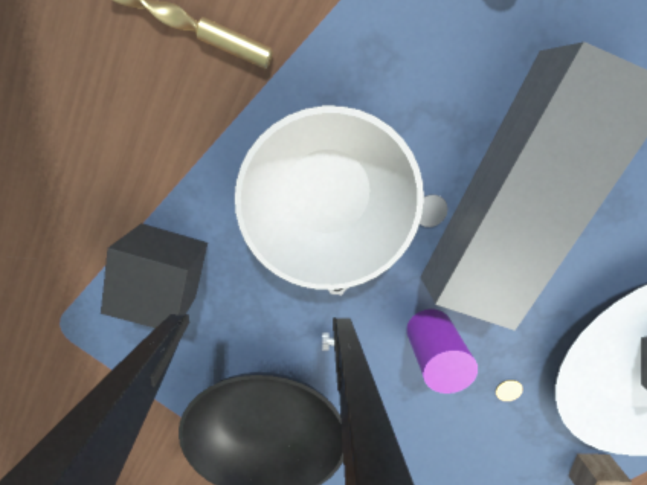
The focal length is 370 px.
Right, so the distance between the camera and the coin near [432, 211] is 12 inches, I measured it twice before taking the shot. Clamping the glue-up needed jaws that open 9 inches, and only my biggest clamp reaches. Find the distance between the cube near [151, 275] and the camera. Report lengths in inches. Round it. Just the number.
10
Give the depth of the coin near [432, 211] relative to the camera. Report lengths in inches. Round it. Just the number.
12
